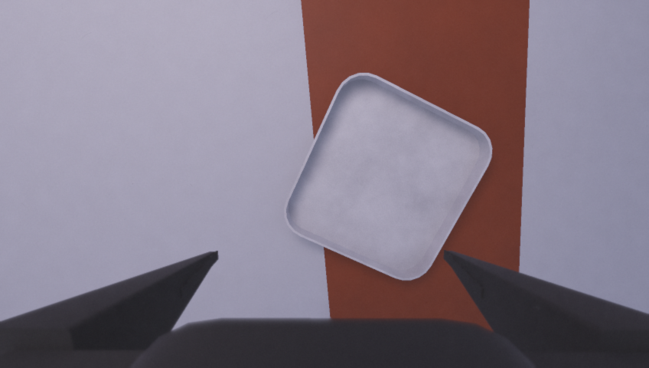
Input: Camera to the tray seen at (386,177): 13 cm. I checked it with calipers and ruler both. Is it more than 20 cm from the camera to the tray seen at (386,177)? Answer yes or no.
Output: no
